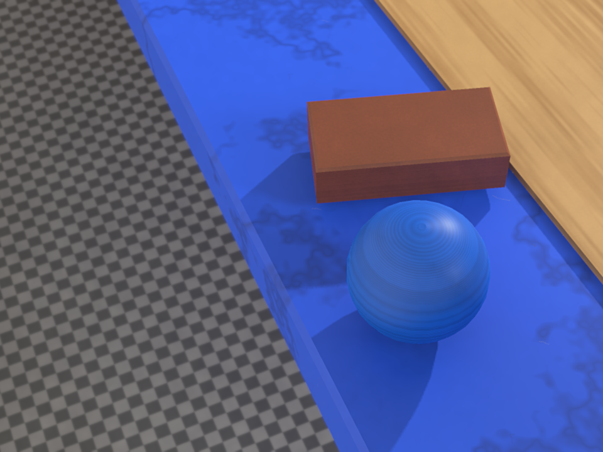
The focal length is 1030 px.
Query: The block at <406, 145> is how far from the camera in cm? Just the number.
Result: 31.7
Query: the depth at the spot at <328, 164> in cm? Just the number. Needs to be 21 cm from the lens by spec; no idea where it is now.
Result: 31.3
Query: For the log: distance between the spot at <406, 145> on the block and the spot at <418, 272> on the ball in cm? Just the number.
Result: 6.3
